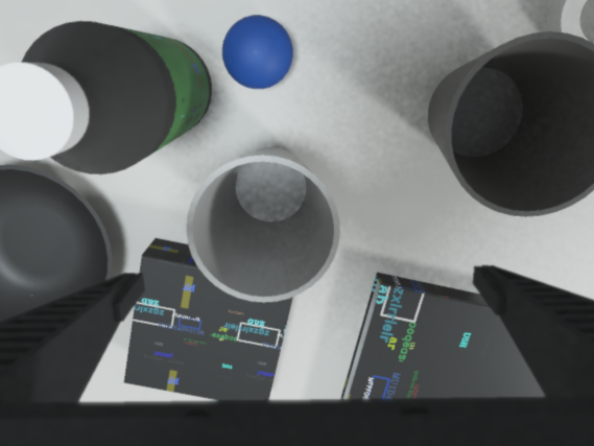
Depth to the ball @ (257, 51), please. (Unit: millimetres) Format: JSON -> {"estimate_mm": 290}
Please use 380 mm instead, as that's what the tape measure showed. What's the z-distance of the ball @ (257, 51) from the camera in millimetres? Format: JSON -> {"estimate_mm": 380}
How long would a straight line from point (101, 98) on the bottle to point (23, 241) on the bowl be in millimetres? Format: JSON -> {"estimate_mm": 293}
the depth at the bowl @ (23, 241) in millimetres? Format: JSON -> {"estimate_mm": 475}
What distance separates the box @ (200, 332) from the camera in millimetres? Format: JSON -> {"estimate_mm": 457}
